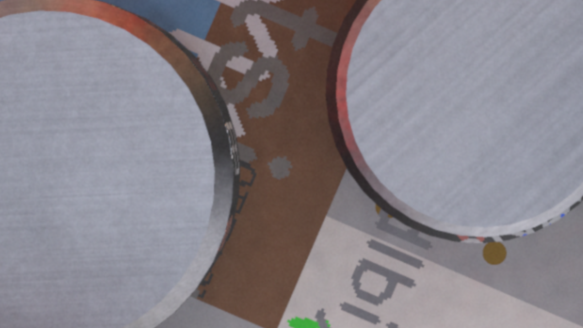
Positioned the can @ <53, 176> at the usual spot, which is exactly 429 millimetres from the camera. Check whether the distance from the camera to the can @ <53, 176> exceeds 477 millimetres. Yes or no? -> No
